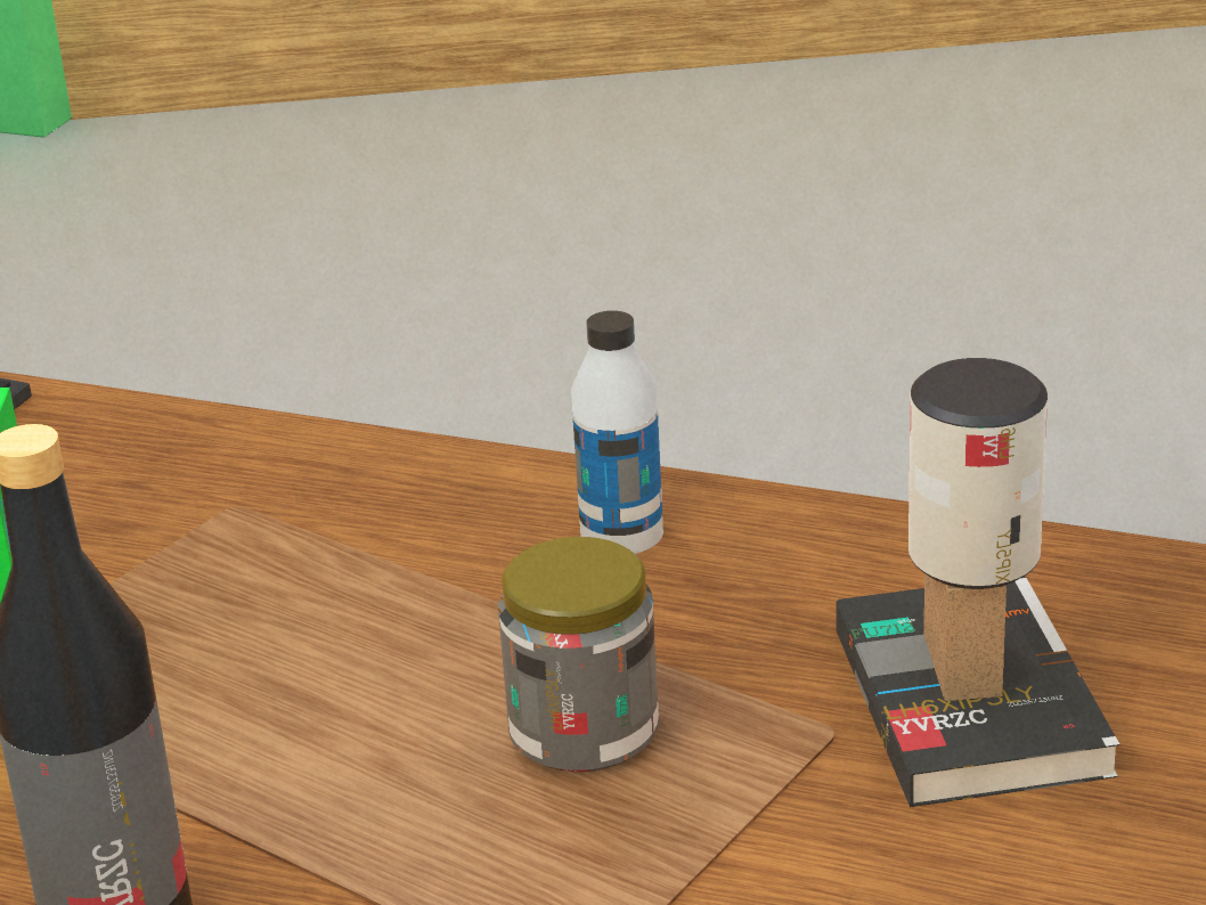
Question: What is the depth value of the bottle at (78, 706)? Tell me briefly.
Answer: Somewhere near 111 centimetres.

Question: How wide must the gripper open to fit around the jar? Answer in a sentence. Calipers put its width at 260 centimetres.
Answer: 260 centimetres can't be right. It looks like about 8.4 centimetres.

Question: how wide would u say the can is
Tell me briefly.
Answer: Around 7.2 centimetres across.

